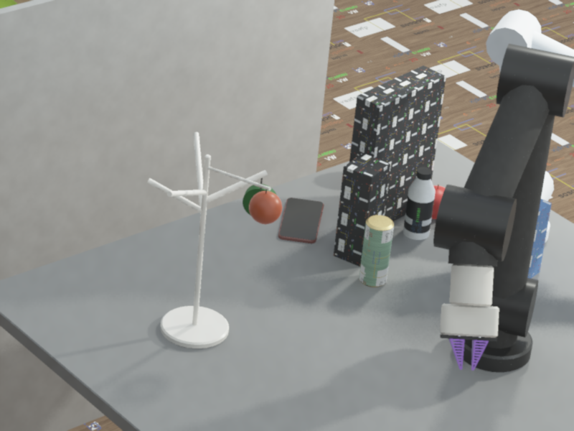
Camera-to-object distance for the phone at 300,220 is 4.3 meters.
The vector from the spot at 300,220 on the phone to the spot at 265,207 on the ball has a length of 0.6 meters.
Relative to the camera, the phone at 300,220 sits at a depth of 4.3 meters.
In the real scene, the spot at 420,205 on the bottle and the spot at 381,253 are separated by 0.2 meters, point to point.
